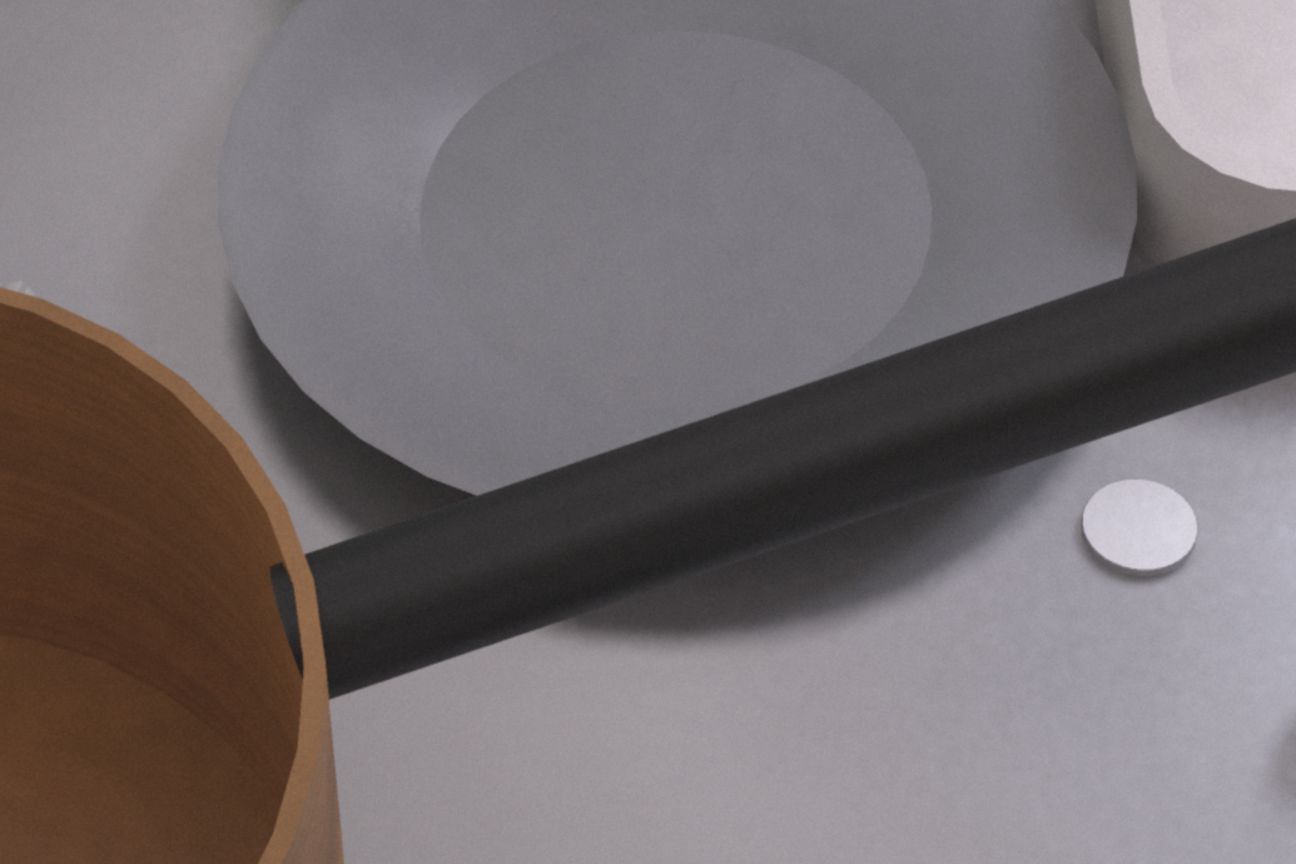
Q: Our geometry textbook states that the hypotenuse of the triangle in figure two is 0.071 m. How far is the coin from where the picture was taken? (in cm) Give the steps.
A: Physical span ~ 2.1 cm
Edge pixels: (1081, 527), (1197, 527)
Apparent span = 1197 - 1081 = 116 px
Focal length ~ 3410 px
Depth = focal length * physical span / apparent span = 3410 * 2.1 / 116 = 61.7 cm
